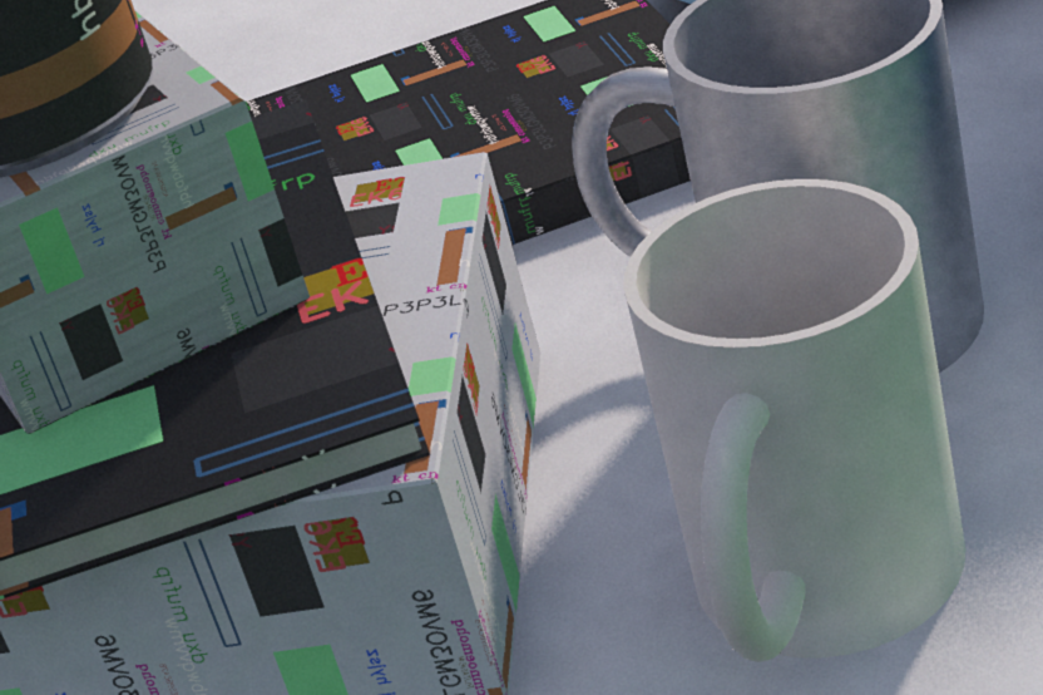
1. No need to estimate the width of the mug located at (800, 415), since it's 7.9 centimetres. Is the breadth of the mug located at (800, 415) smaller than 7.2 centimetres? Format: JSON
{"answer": false}
